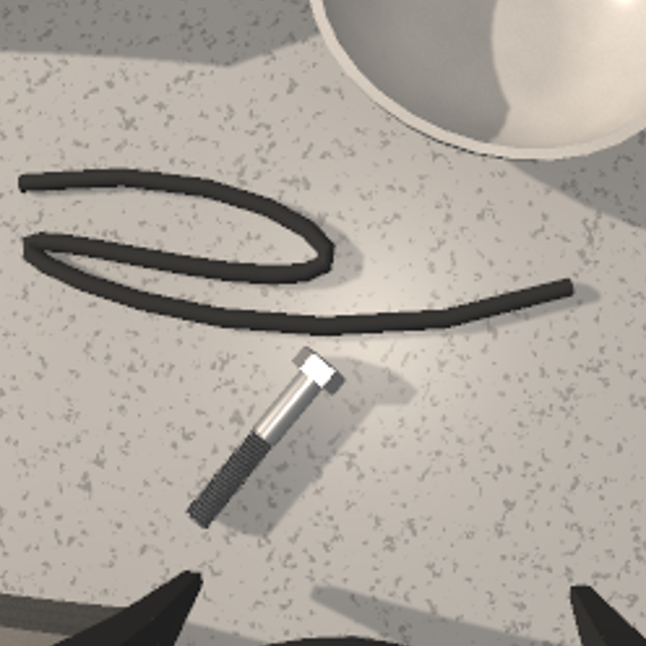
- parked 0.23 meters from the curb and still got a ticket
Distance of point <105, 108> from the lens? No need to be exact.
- ~0.21 meters.
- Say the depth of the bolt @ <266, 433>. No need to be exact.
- ~0.19 meters.
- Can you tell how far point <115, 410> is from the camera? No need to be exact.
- ~0.2 meters.
